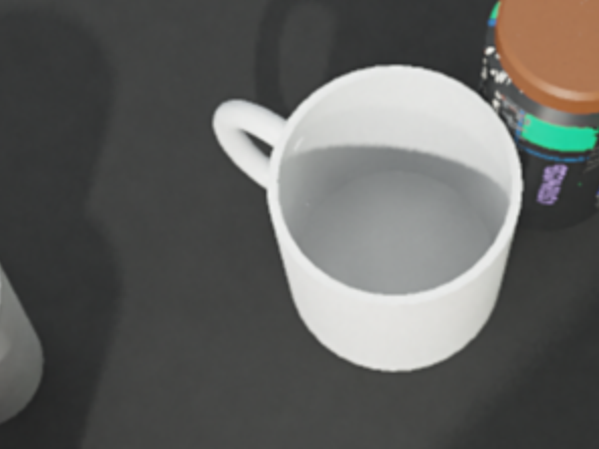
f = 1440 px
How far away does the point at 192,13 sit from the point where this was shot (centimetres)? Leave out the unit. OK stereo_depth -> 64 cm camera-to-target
64
